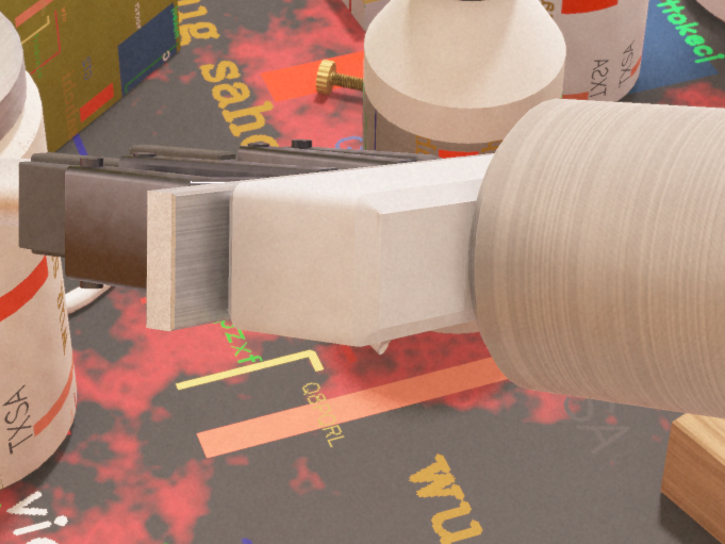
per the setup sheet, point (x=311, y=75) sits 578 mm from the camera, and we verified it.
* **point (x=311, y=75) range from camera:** 578 mm.
